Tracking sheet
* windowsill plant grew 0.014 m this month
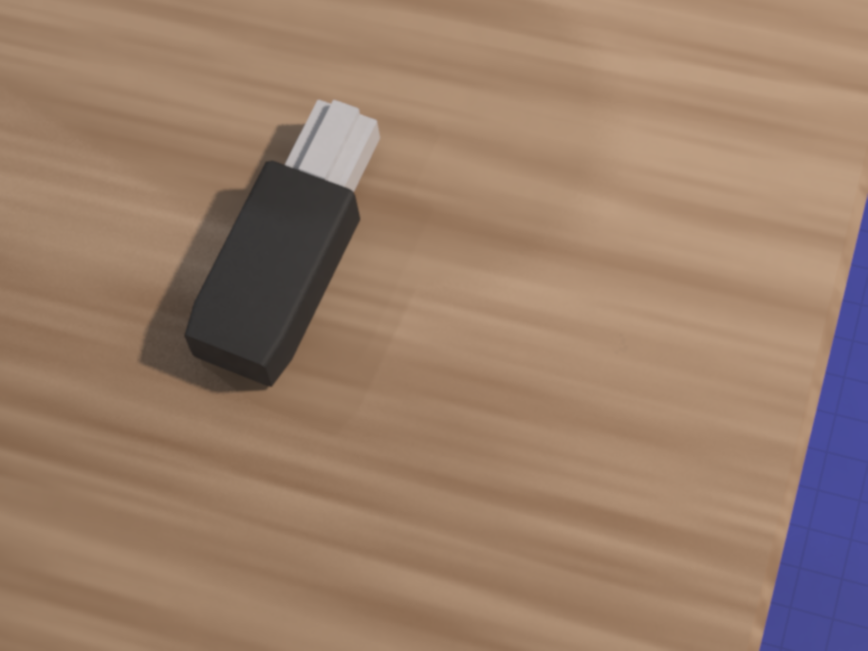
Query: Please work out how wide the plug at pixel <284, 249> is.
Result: Looks like 0.019 m.
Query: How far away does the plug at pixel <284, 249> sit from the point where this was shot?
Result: 0.387 m, roughly.
